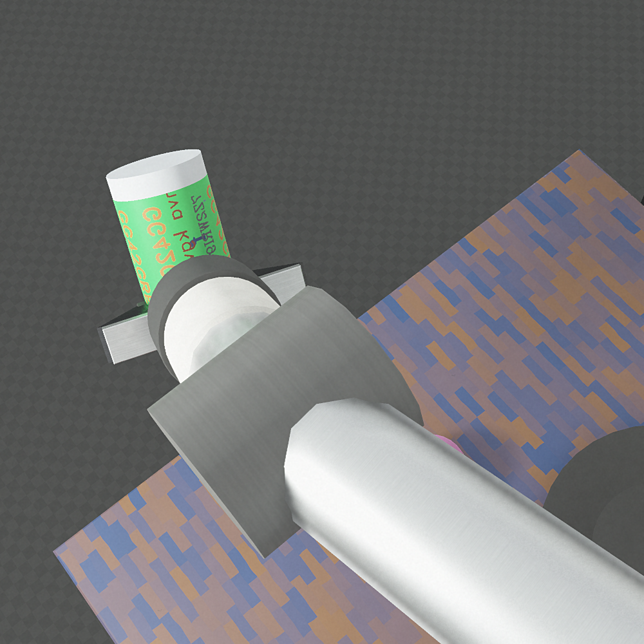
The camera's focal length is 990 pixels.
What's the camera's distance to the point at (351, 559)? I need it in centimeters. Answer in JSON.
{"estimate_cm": 40}

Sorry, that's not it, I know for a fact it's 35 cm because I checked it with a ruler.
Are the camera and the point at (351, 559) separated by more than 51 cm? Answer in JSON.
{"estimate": false}

